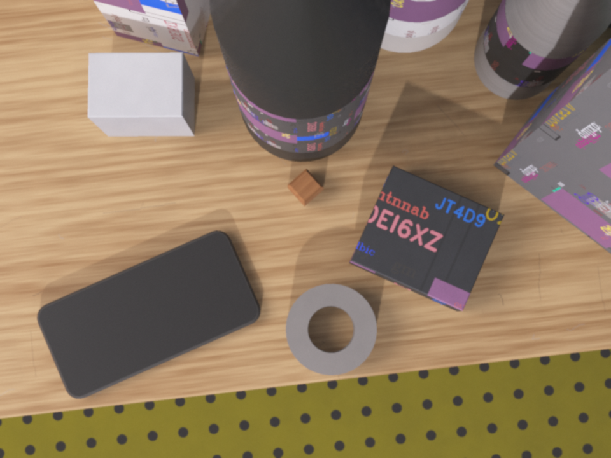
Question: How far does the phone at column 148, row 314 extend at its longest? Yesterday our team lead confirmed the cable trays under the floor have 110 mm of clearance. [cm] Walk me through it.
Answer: Distance from the camera ≈ 70.6 cm
Endpoints: (52, 356), (245, 272)
Size in the image = √((245 - 52)² + (356 - 272)²) = 210 px
Focal length ≈ 1020 px
Actual size = distance from the camera × size in the image / focal length = 70.6 × 210 / 1020 = 14.5 cm
